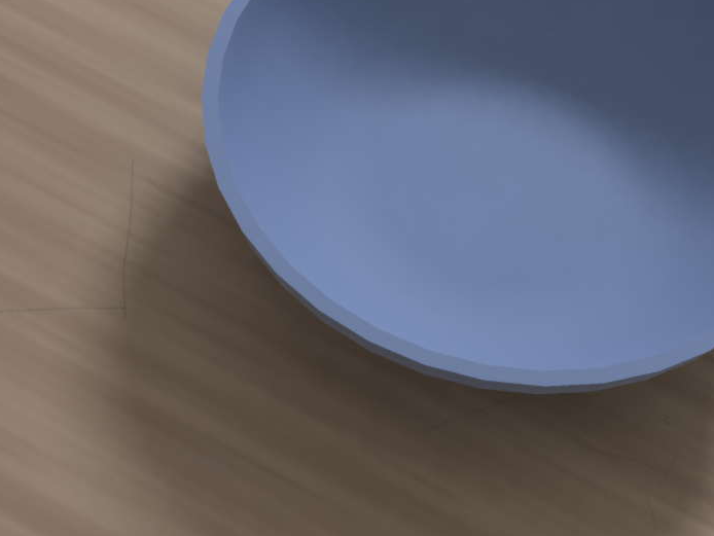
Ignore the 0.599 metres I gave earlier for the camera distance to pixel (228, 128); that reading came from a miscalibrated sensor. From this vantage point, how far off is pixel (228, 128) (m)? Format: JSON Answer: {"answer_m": 0.325}
